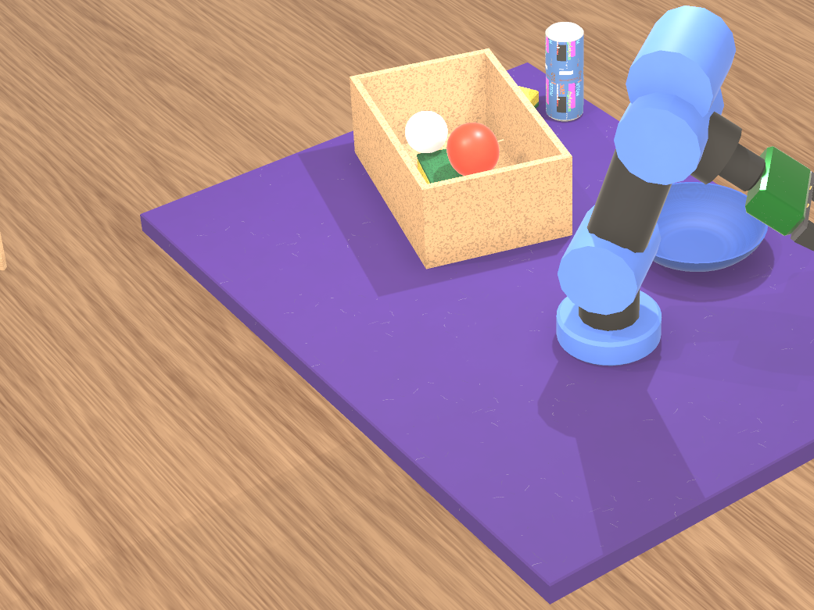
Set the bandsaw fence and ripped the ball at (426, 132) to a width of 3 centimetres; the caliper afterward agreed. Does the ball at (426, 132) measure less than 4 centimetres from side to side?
yes
